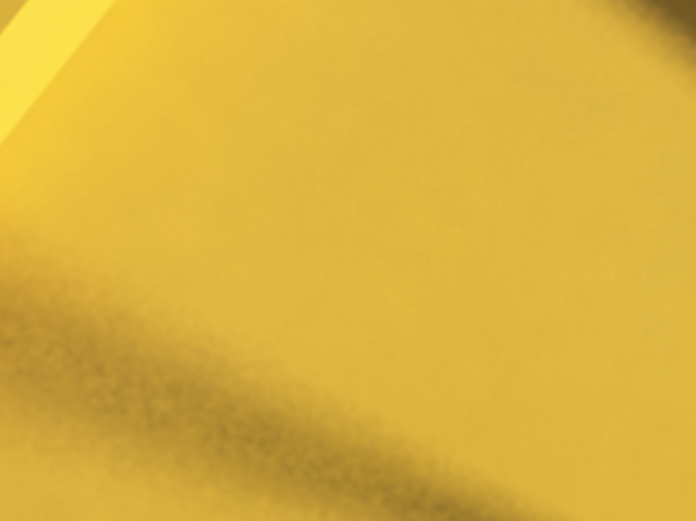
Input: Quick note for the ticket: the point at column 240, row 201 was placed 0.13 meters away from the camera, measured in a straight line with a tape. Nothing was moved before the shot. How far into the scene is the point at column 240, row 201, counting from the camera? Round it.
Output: 0.13 meters
